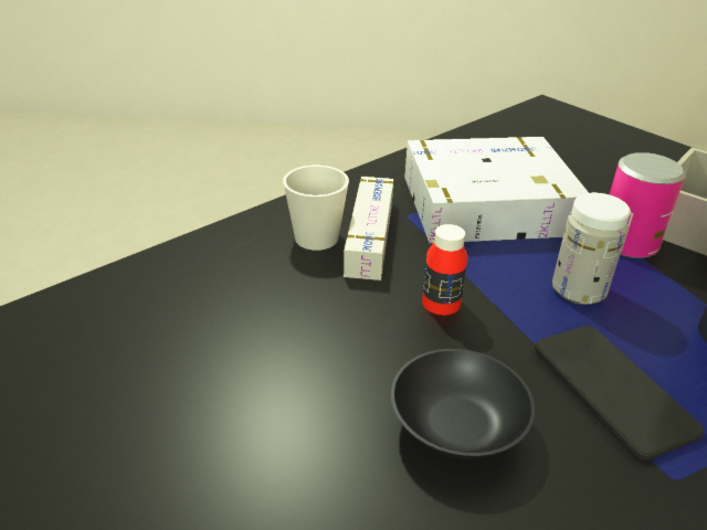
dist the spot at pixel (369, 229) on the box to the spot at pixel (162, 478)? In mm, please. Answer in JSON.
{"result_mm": 367}

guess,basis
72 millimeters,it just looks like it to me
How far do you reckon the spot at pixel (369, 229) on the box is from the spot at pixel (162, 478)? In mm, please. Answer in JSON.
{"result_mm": 367}

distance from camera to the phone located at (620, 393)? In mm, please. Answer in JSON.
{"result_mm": 613}

